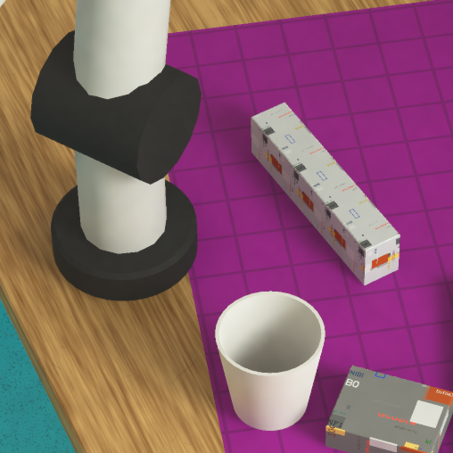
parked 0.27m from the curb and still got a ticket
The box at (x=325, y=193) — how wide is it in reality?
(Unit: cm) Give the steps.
Depth ≈ 225.7 cm
Endpoints: (302, 211), (347, 174)
Apparent size = √((347 − 302)² + (211 − 174)²) = 58 px
Focal length ≈ 2640 px
Actual size = depth × apparent size / focal length = 225.7 × 58 / 2640 = 5.0 cm
